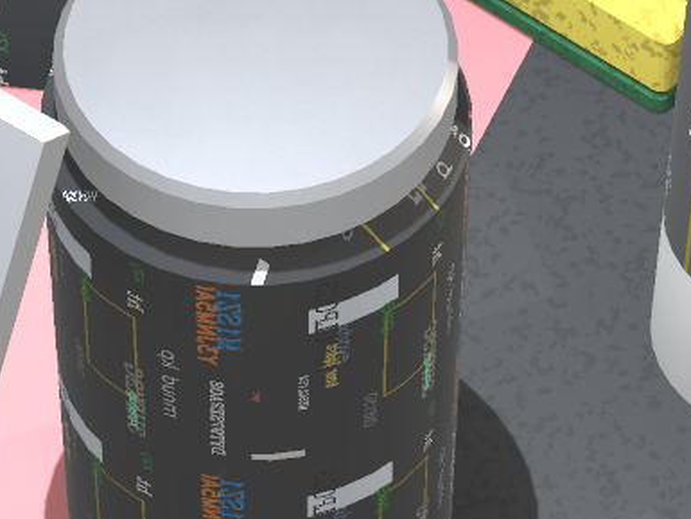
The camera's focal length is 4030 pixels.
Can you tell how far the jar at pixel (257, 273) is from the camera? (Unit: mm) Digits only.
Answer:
734
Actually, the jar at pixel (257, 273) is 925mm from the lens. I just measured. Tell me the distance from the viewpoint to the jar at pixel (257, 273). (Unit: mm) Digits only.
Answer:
925
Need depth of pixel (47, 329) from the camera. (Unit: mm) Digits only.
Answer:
1126
